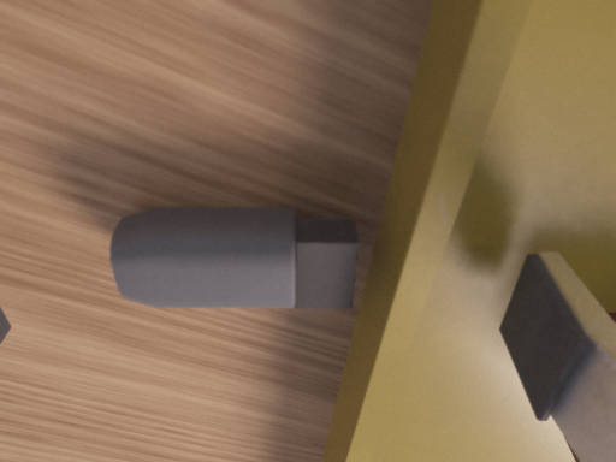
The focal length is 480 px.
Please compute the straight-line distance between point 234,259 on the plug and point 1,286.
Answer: 2 inches
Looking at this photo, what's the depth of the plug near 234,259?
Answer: 3 inches
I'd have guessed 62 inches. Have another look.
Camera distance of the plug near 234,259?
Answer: 3 inches
